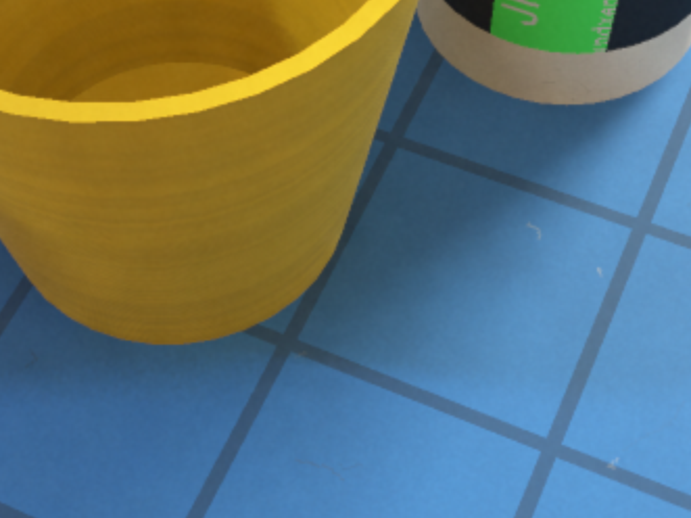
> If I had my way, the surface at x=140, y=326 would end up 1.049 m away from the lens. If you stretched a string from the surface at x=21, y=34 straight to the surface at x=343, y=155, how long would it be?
around 0.074 m
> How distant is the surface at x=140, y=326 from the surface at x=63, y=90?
around 0.055 m
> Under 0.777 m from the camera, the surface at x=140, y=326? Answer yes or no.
yes
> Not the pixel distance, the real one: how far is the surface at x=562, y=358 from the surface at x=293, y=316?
around 0.046 m
